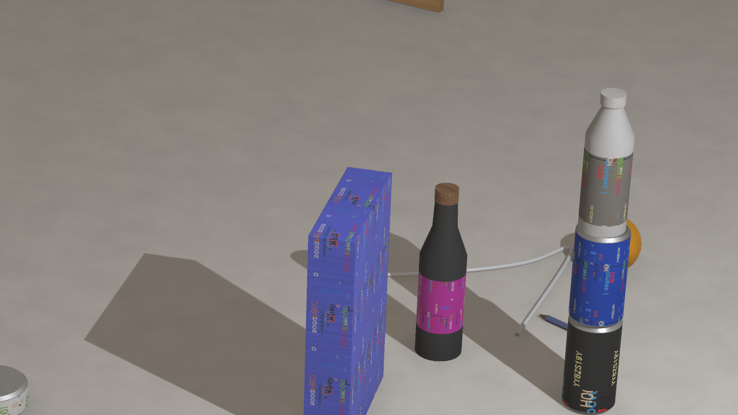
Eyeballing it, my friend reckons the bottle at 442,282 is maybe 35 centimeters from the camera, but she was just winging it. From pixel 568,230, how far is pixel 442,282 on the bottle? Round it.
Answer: ~44 centimeters
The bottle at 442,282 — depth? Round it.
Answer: ~289 centimeters
